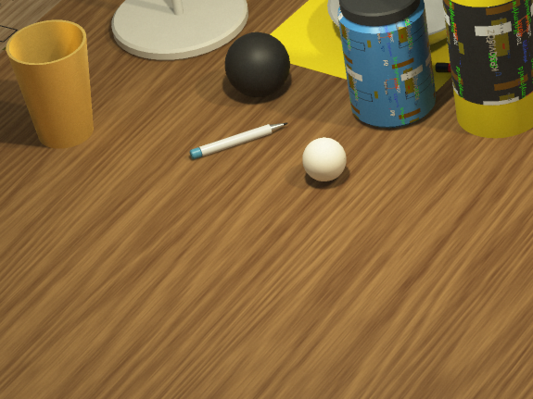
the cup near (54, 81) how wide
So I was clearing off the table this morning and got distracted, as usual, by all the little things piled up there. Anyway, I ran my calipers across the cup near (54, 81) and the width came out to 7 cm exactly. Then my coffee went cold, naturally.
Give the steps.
Actual span ≈ 7.0 cm (your figure)
So the width is 7.0 cm.
